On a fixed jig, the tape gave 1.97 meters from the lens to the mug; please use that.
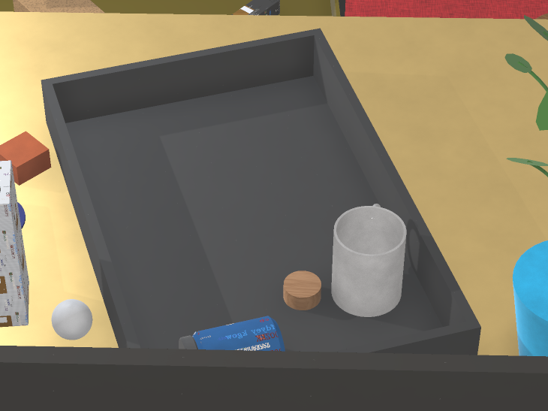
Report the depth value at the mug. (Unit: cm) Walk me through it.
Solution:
Distance from the camera ≈ 197.0 cm, as given
There's nothing to calculate: the depth is 197.0 cm.
